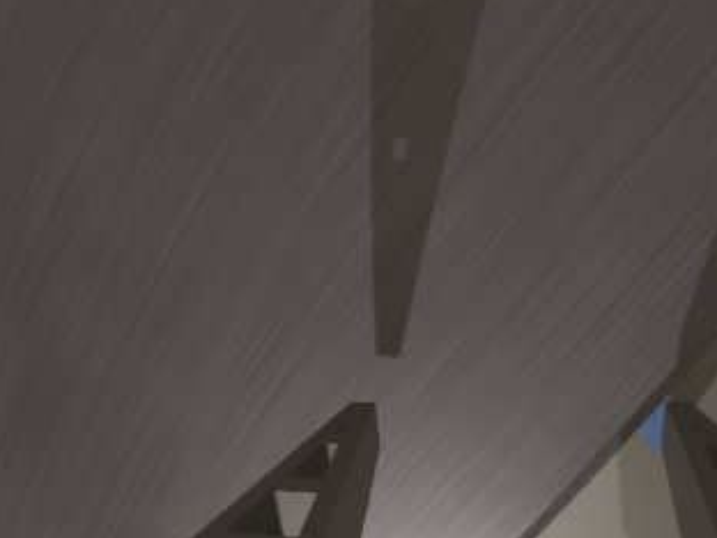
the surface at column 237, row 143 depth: 0.129 metres
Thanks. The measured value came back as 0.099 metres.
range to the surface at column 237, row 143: 0.099 metres
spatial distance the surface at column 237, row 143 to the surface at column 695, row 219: 0.059 metres
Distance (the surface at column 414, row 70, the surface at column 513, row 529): 0.067 metres
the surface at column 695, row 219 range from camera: 0.087 metres
